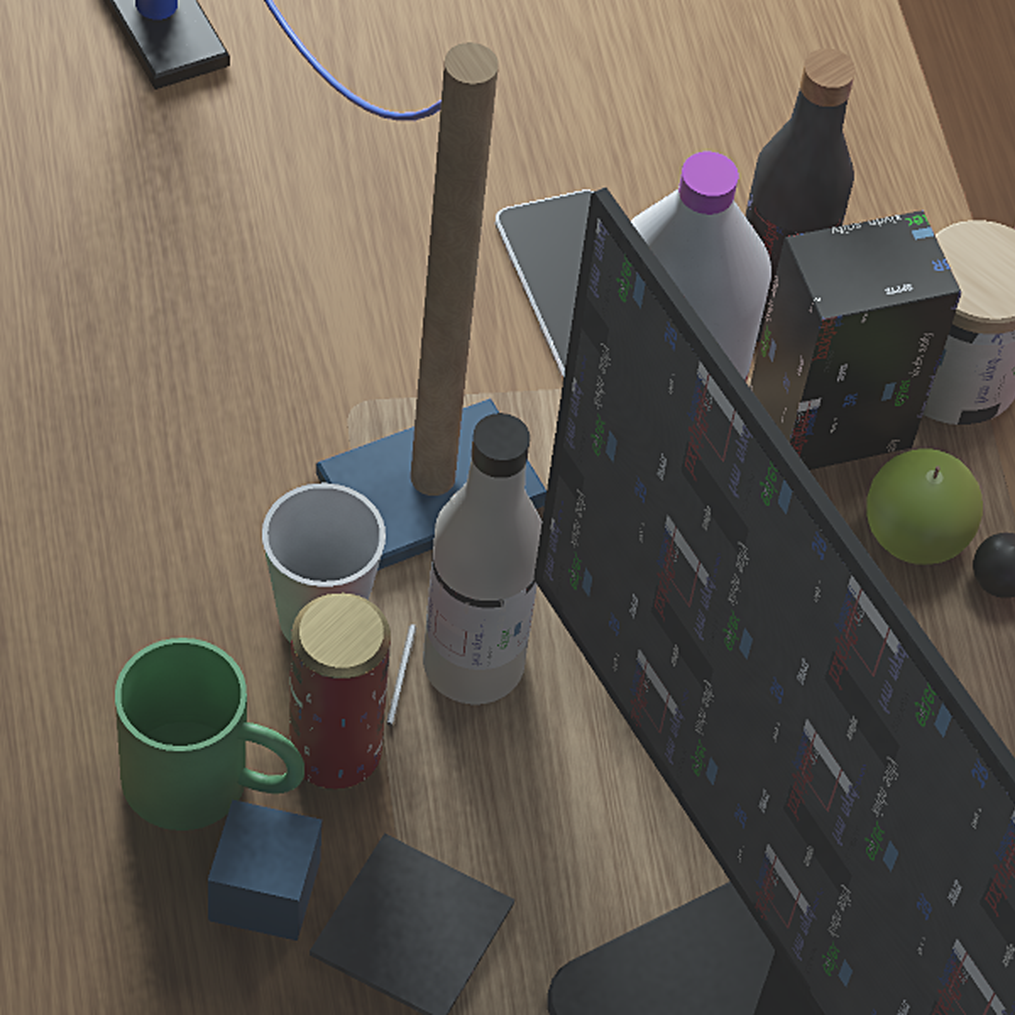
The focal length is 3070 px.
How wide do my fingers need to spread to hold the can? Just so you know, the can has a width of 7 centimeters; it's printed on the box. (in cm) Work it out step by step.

Physical size ~ 7.0 cm (from the question)
So the width is 7.0 cm.
